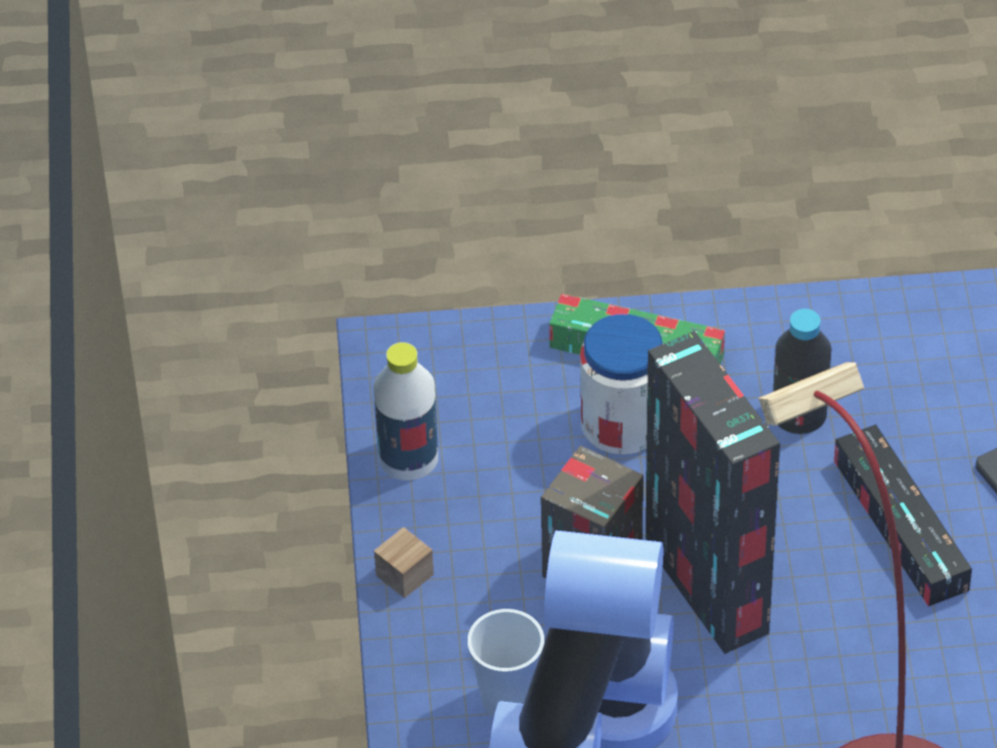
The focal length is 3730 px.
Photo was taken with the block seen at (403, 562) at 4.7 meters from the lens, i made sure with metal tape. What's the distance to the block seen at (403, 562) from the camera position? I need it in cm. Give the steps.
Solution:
Depth = 470.0 cm (your figure)
No estimate is needed, so the answer is 470.0 cm.
